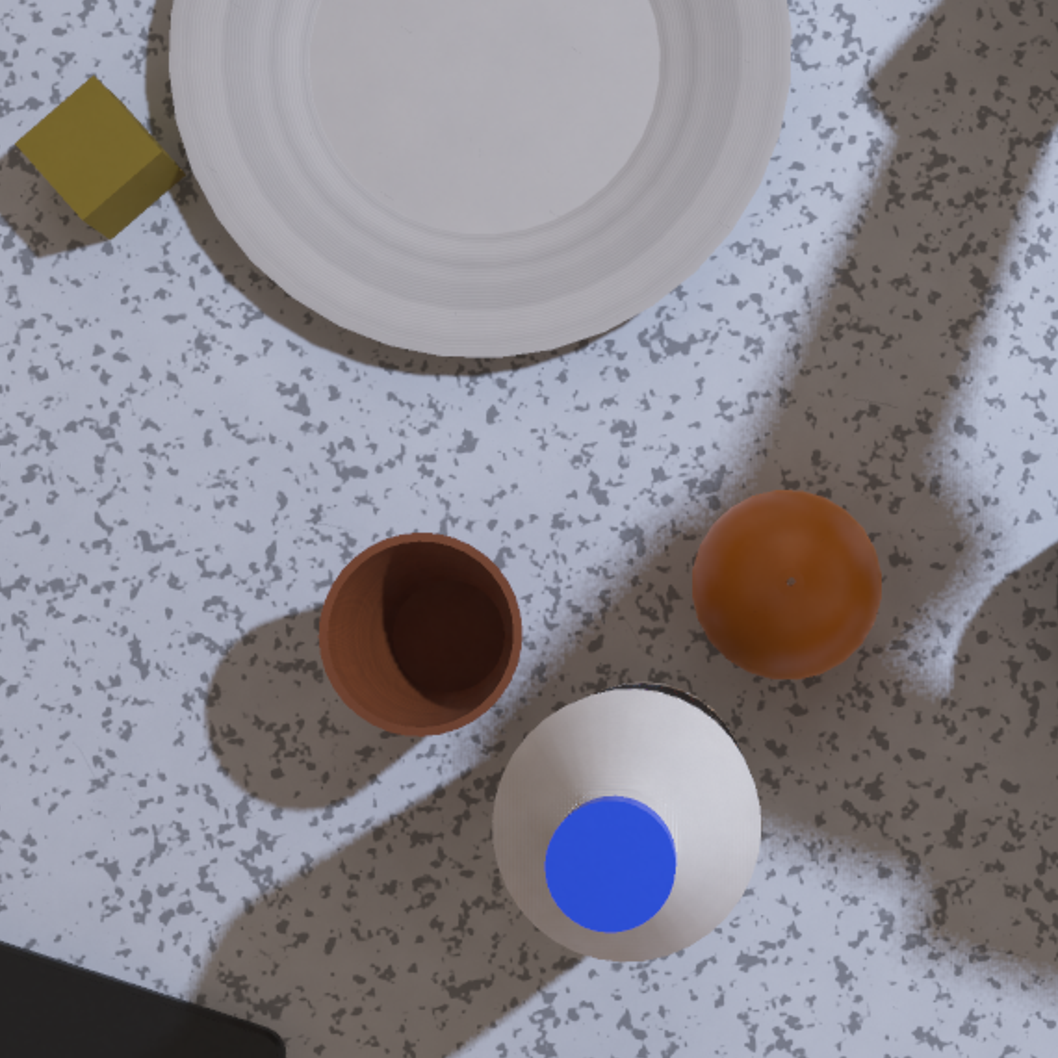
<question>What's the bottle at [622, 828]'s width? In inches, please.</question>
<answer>2.9 inches</answer>
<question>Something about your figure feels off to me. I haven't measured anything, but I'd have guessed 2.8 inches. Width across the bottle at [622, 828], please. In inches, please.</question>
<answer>2.9 inches</answer>
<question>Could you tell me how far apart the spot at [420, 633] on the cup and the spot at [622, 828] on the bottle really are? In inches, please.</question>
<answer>12.3 inches</answer>
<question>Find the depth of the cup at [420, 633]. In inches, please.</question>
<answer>31.2 inches</answer>
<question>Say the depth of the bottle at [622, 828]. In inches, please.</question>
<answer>19.4 inches</answer>
